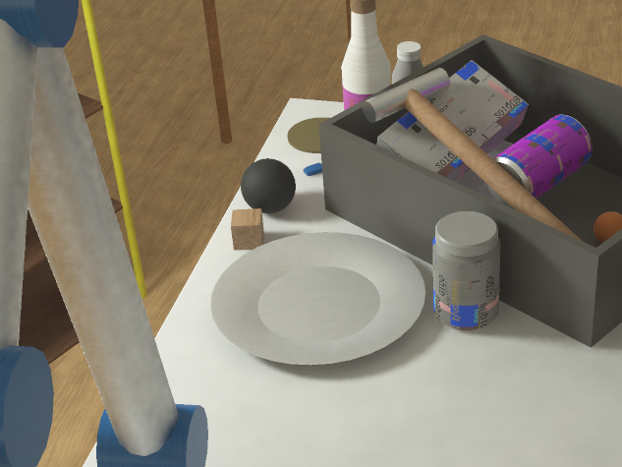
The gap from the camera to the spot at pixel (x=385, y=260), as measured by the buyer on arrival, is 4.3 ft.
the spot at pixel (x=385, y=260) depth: 4.3 ft.
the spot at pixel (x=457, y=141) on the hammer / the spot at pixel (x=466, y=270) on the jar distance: 0.6 ft.
